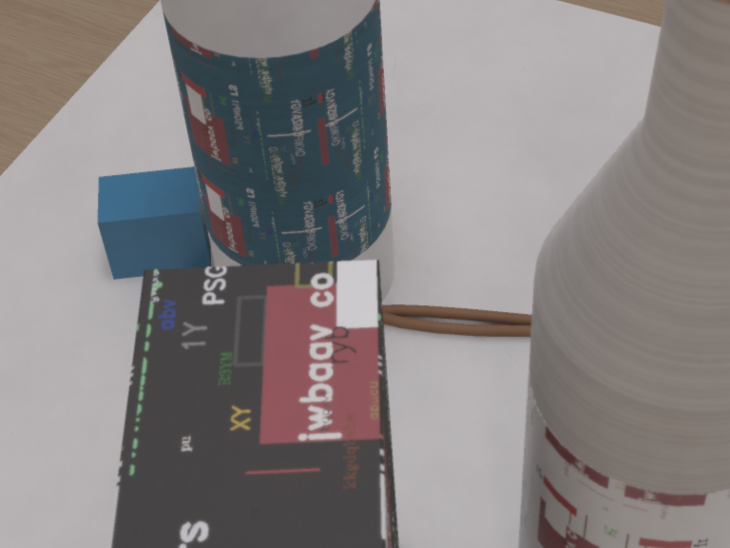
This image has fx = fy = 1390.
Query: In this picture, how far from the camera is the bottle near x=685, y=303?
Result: About 0.306 m
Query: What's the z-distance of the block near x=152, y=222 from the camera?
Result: About 0.578 m
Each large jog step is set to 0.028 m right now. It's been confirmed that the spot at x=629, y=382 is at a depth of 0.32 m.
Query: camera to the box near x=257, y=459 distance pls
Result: About 0.35 m
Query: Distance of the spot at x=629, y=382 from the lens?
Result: 0.32 m
